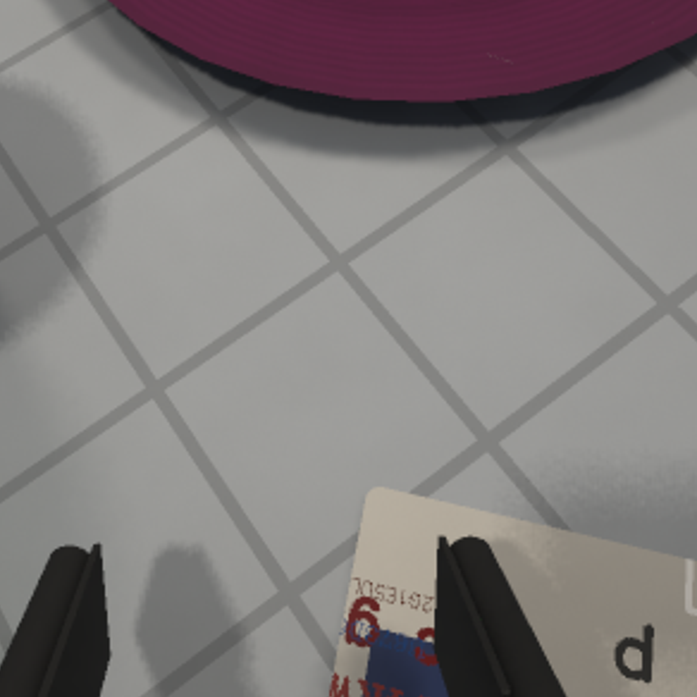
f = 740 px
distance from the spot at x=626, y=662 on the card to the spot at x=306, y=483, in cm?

7.1 centimeters

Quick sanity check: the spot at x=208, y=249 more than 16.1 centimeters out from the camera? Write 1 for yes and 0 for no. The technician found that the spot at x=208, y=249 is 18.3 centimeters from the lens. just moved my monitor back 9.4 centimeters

1

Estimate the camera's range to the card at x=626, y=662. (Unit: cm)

15.8 centimeters

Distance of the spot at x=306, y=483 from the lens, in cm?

16.7 centimeters

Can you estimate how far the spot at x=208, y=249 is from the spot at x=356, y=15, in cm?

7.5 centimeters

